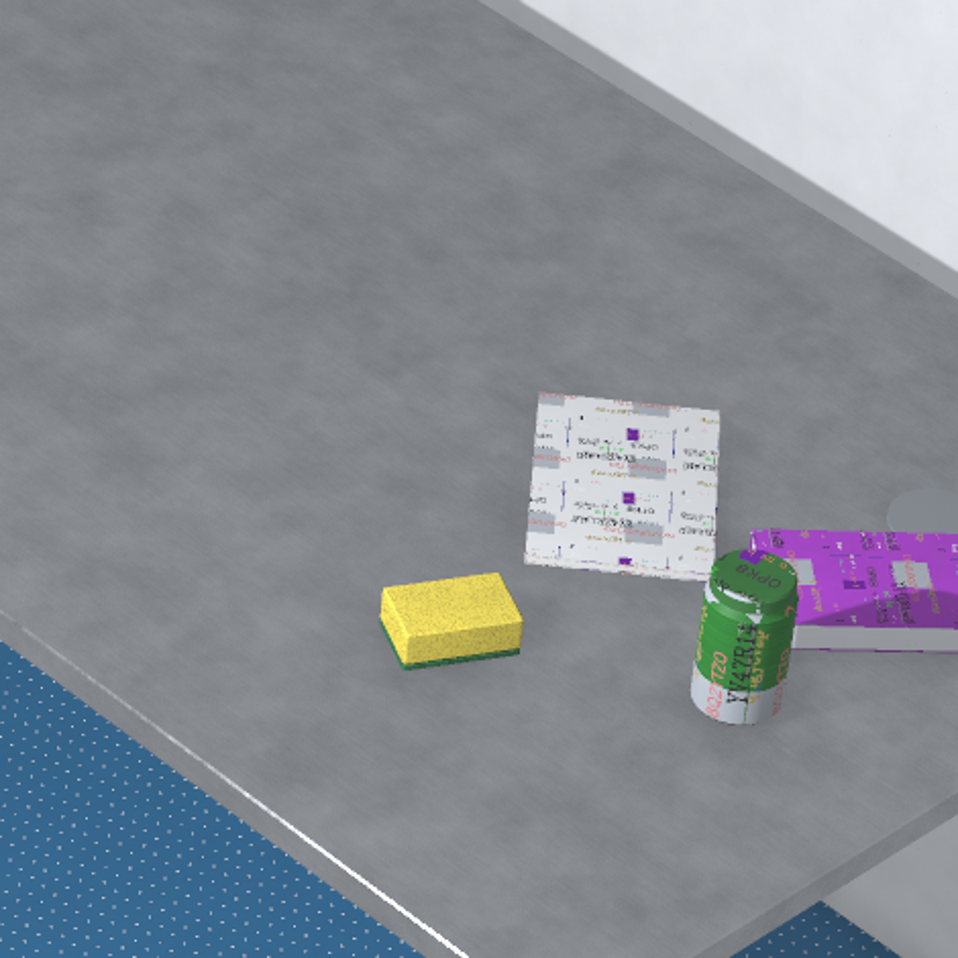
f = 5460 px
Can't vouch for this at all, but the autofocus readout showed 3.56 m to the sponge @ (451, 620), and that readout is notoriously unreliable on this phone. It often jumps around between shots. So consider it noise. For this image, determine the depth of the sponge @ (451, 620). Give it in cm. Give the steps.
True size: about 10.9 cm
Endpoints: (383, 631), (518, 611)
Size in the image = sqrt((518 - 383)^2 + (631 - 611)^2) = 136 px
Distance from the camera = focal length * true size / size in the image = 5460 * 10.9 / 136 = 437.6 cm
